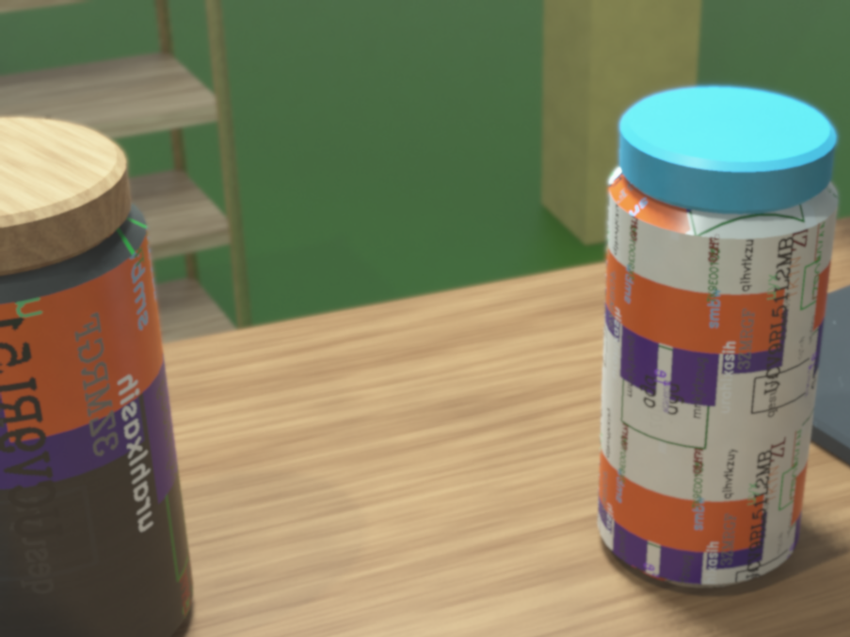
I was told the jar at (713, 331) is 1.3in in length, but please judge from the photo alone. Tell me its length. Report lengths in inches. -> Approximately 5.8in
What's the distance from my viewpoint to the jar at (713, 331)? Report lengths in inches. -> Approximately 16.7in
